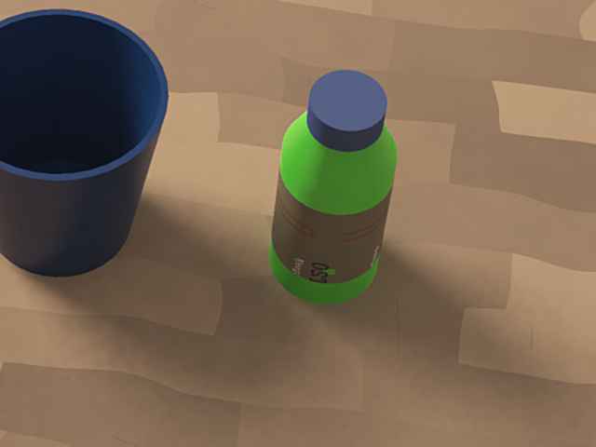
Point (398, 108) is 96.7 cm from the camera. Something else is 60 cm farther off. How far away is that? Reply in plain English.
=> That comes to 156.7 cm.
